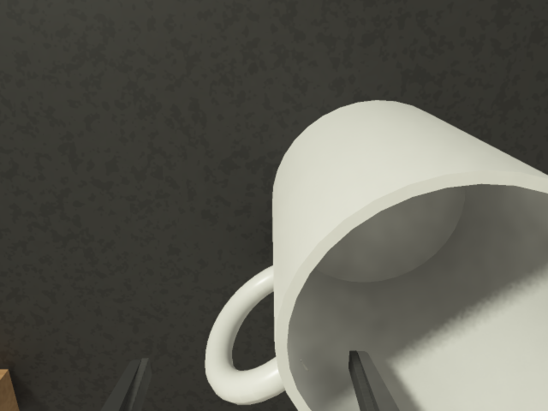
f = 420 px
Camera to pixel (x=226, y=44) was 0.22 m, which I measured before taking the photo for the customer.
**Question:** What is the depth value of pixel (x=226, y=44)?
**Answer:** 0.22 m

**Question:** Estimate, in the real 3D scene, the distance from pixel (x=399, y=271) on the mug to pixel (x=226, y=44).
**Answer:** around 0.17 m

